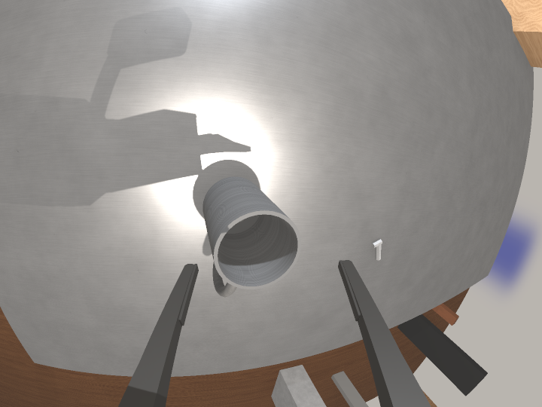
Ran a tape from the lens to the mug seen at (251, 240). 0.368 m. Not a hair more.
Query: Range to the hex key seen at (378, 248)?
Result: roughly 0.524 m
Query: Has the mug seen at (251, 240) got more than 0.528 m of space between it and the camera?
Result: no
